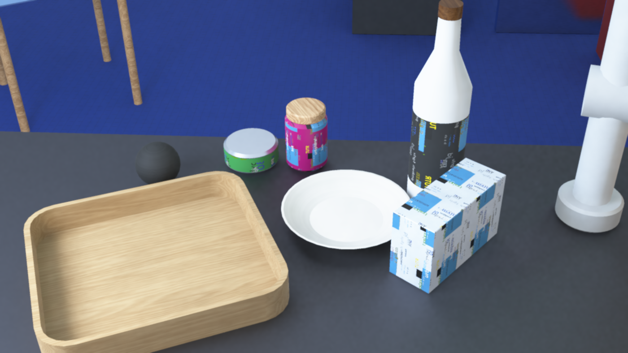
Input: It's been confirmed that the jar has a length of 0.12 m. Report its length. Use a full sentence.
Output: Along its longest axis, the jar measures 0.12 m.
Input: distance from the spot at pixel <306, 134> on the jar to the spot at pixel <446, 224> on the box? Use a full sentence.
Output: Taking depth into account, the spot at pixel <306, 134> on the jar and the spot at pixel <446, 224> on the box are 0.325 m apart.
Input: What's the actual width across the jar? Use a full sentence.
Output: Width-wise, the jar comes in at 0.067 m.
